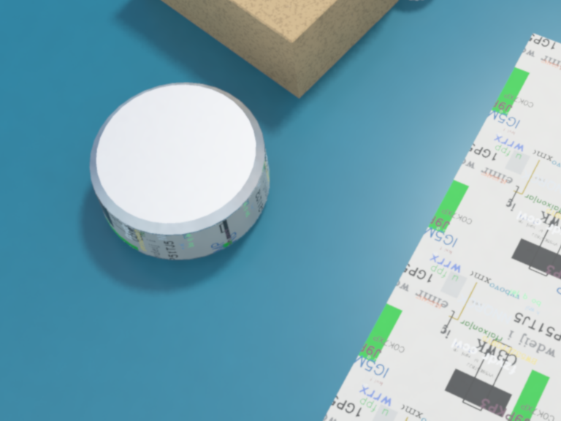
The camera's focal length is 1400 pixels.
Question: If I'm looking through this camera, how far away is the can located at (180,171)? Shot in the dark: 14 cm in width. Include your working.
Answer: Physical size ≈ 8.3 cm
Endpoints: (98, 199), (264, 143)
Apparent size = sqrt((264 - 98)^2 + (199 - 143)^2) = 175 px
Depth = focal length * physical size / apparent size = 1400 * 8.3 / 175 = 66.4 cm
